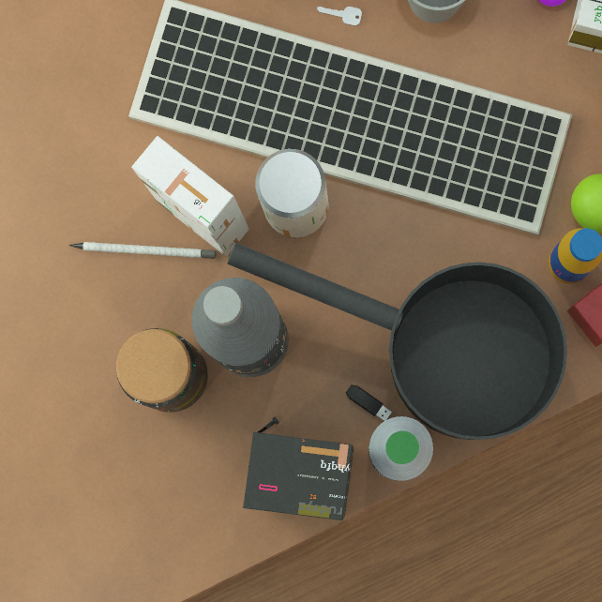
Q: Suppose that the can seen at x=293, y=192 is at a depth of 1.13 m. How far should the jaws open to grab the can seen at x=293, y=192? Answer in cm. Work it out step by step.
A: Distance from the camera ~ 113.0 cm, as given
Opposite edges: (261, 203), (324, 182)
Apparent size = sqrt((324 - 261)**2 + (203 - 182)**2) = 66 px
Focal length ~ 1460 px
Physical size = distance from the camera * apparent size / focal length = 113.0 * 66 / 1460 = 5.1 cm
